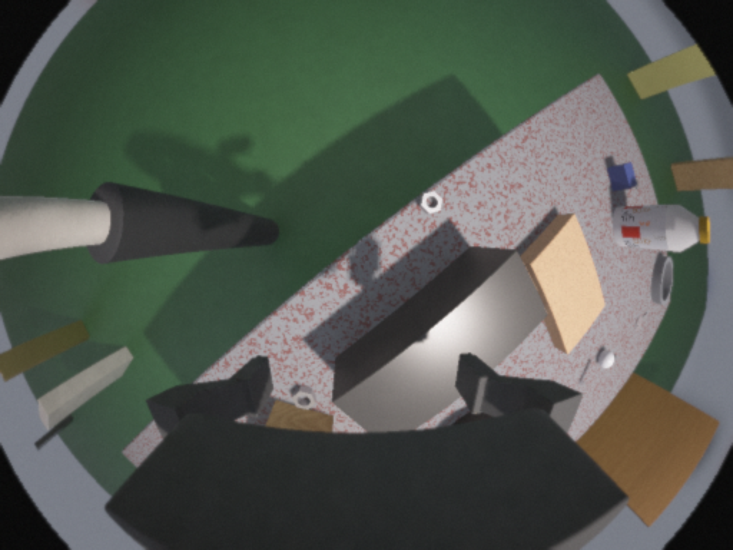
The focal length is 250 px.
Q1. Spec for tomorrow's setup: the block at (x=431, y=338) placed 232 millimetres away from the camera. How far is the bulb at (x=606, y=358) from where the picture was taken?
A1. The camera is 224 millimetres from the bulb at (x=606, y=358).

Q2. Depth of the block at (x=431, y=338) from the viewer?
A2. 143 millimetres or so.

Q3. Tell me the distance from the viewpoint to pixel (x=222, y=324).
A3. Maybe 808 millimetres.

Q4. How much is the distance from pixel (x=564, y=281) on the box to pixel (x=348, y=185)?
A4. 702 millimetres

